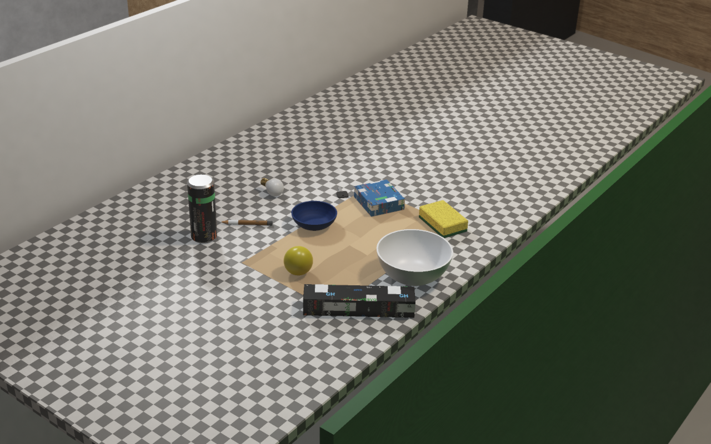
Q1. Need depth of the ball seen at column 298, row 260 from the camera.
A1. 1.87 meters.

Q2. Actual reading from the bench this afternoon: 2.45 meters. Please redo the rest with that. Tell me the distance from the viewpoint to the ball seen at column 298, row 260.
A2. 2.45 meters.

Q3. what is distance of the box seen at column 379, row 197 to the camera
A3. 2.76 meters.

